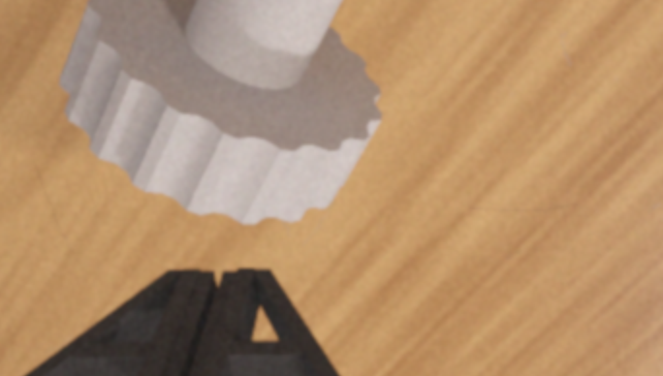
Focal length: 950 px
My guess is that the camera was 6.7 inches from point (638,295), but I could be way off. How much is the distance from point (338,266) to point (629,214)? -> They're about 2.4 inches apart.
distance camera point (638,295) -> I'd say 7.9 inches.
